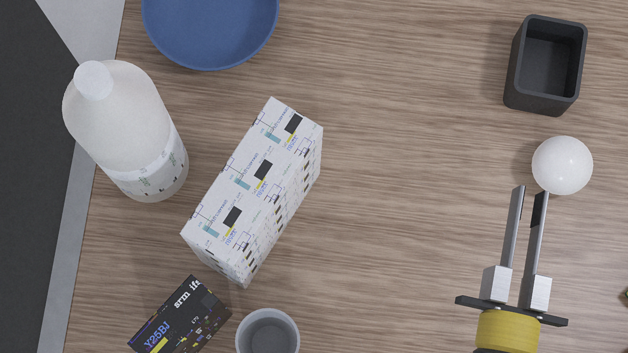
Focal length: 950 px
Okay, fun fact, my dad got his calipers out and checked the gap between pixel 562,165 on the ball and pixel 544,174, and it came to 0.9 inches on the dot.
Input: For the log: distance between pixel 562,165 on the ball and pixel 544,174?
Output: 0.9 inches
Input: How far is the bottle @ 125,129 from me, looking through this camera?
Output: 32.4 inches
